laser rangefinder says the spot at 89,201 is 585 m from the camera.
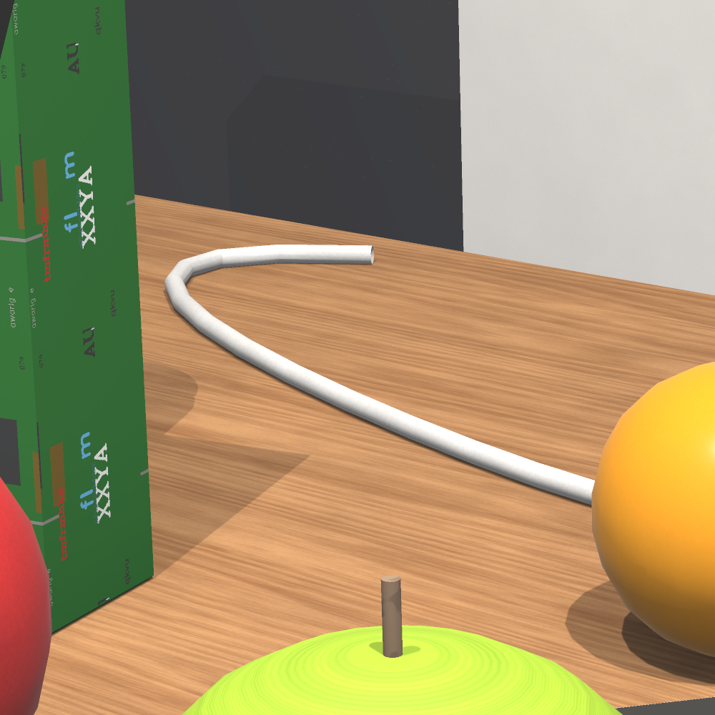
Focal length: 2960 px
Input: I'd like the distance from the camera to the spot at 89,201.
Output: Roughly 585 millimetres. The 585 m figure must have the wrong number or unit.
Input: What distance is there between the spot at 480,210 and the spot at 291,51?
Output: 910 millimetres
